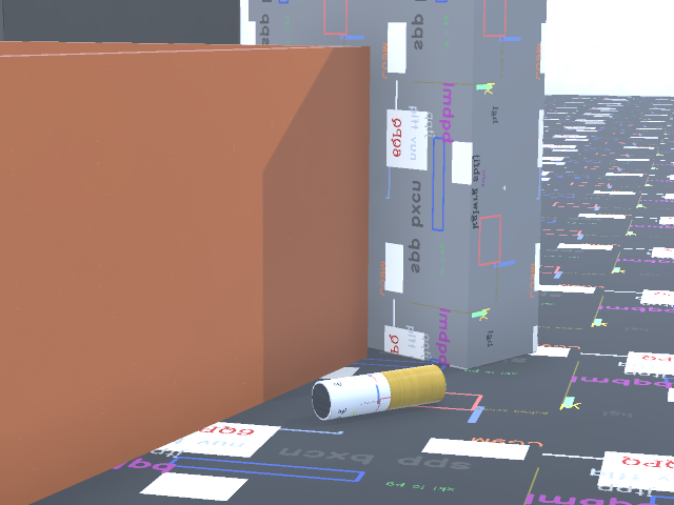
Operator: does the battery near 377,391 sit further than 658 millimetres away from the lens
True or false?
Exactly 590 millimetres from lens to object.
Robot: false
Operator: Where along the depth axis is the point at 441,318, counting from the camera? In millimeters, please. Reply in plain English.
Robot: Depth: 678 millimetres.
